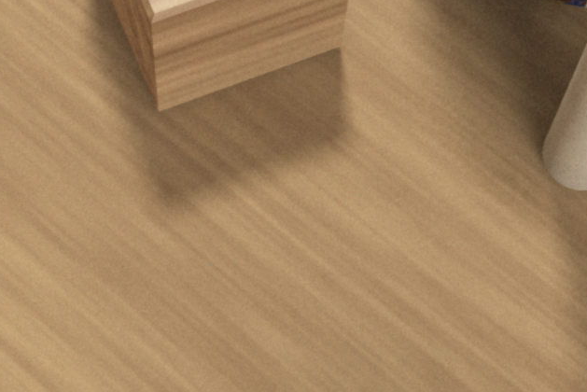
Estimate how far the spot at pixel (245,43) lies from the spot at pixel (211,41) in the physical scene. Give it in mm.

10

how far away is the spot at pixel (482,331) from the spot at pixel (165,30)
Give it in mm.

87

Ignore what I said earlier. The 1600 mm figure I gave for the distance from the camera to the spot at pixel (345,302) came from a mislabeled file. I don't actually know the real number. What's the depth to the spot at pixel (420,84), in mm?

356

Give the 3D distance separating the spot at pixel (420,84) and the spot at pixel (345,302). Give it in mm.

52

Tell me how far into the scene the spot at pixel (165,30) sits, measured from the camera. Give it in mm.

318

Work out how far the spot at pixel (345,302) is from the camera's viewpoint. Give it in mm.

337

